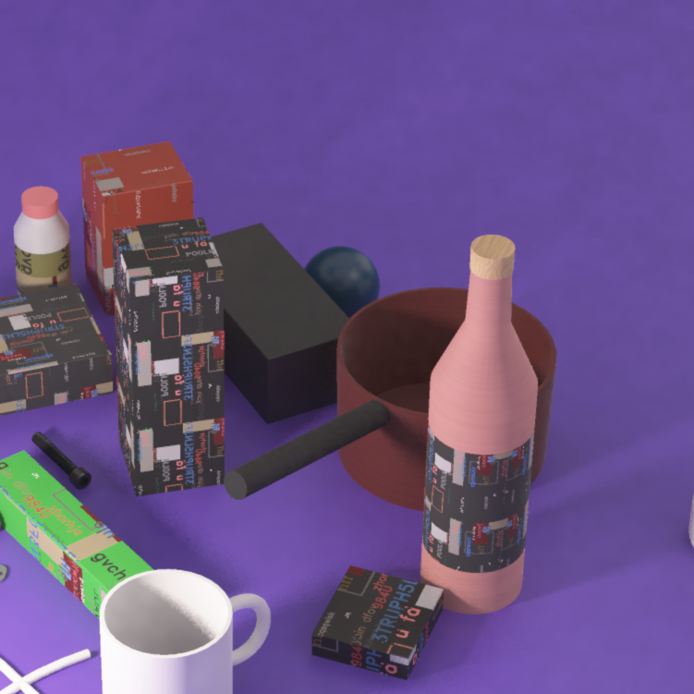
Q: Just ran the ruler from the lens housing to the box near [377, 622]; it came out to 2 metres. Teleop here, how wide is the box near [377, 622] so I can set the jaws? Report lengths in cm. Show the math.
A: Distance ≈ 200.0 cm (given)
Endpoints: (326, 608), (429, 635)
Size in pixels = √((429 - 326)² + (635 - 608)²) = 106 px
Focal length ≈ 2780 px
True size = distance × size in pixels / focal length = 200.0 × 106 / 2780 = 7.6 cm
